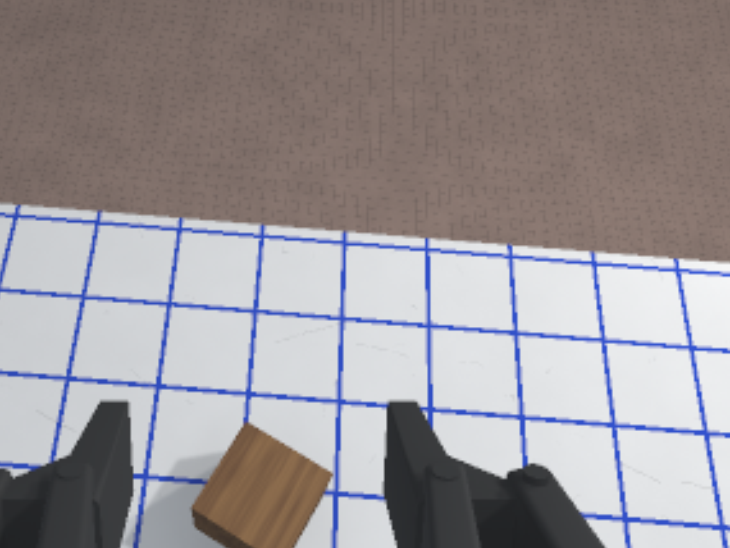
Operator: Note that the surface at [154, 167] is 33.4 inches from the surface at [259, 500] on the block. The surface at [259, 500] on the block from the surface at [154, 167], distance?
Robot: Straight-line distance, the surface at [259, 500] on the block to the surface at [154, 167]: 33.4 inches.
